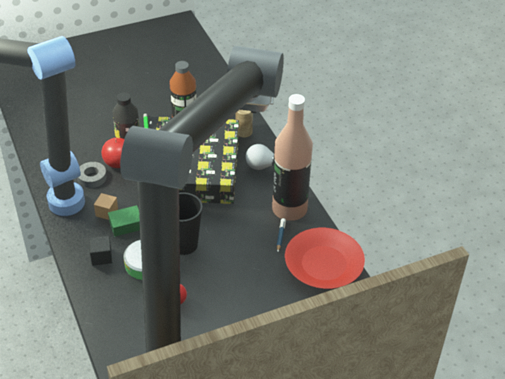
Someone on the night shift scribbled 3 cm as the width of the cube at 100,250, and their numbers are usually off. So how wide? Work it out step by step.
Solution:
Distance from the camera ≈ 177.3 cm
Edge pixels: (89, 252), (111, 249)
Span in the image = √((111 − 89)² + (252 − 249)²) = 22 px
Focal length ≈ 890 px
True span = distance from the camera × span in the image ÷ focal length = 177.3 × 22 ÷ 890 = 4.4 cm
